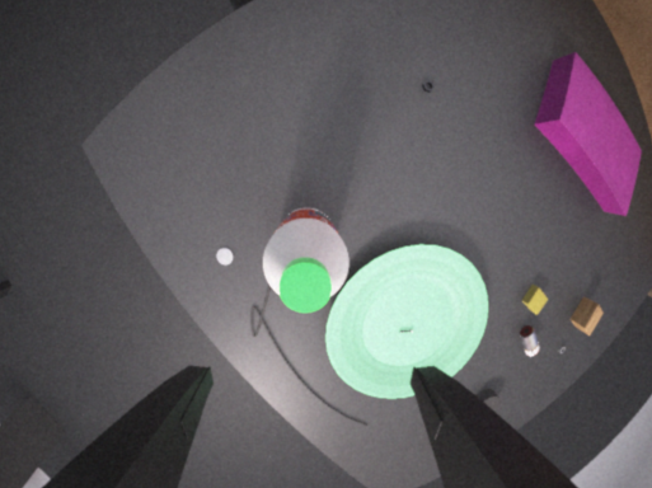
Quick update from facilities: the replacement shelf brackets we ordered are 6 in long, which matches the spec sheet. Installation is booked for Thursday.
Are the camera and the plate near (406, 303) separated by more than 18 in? no
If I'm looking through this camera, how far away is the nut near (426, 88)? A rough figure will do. 11 in
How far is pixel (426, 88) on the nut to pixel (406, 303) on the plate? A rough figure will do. 10 in
